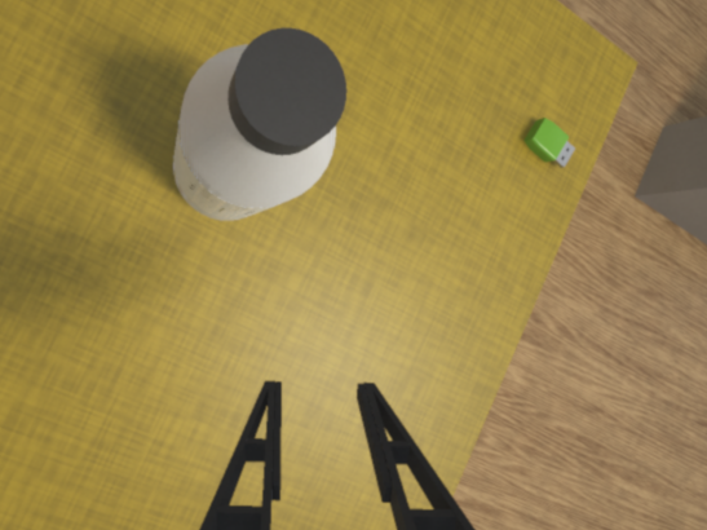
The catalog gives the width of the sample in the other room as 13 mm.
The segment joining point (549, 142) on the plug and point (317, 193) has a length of 146 mm.
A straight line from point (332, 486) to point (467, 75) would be 247 mm long.
